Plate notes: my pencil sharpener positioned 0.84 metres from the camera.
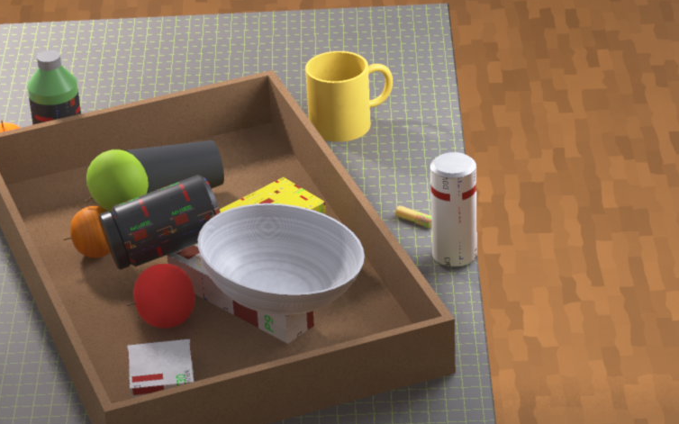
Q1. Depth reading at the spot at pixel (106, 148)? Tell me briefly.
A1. Depth: 2.89 metres.

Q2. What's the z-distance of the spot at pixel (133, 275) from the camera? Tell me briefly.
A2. Looks like 2.69 metres.

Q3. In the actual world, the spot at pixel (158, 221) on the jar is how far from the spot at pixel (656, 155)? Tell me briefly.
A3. ~1.59 metres

